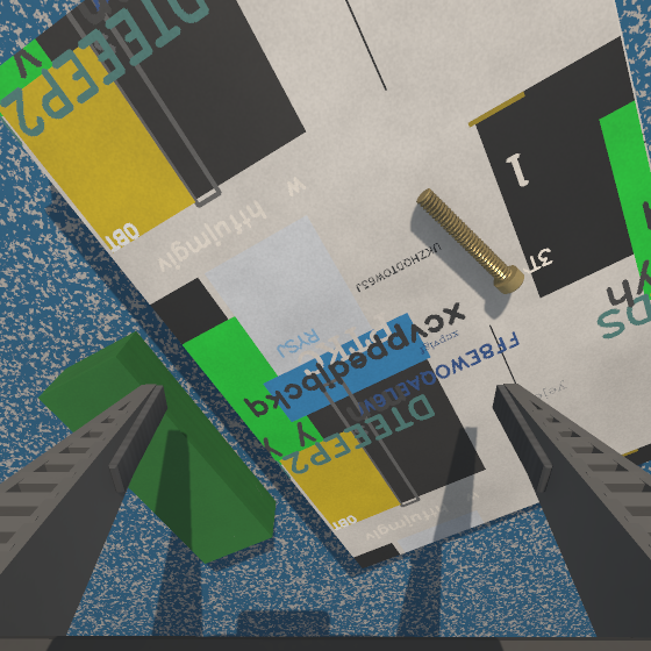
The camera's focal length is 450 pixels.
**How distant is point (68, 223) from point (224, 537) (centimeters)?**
It's about 13.2 centimeters.

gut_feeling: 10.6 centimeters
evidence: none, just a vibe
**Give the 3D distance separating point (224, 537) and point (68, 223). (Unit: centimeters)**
Just about 13.2 centimeters.

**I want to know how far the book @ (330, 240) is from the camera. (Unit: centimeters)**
About 12.5 centimeters.

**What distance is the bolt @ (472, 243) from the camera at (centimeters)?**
That's 12 centimeters.

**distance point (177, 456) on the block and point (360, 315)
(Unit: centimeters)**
I'd say 8.7 centimeters.

